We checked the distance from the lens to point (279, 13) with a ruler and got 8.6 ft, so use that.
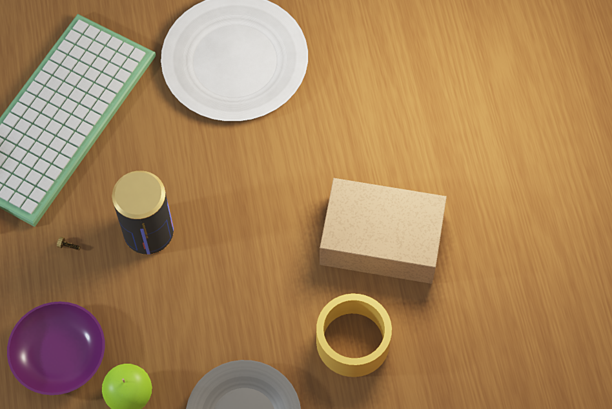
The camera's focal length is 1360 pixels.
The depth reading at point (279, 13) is 8.6 ft.
